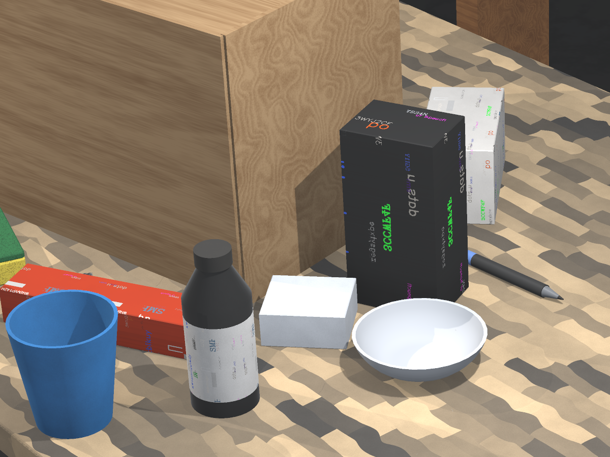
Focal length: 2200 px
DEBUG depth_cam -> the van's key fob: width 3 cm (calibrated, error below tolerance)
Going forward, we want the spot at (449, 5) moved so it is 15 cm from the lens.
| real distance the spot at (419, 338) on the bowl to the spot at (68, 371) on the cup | 31 cm |
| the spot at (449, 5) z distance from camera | 475 cm |
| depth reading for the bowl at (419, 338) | 183 cm |
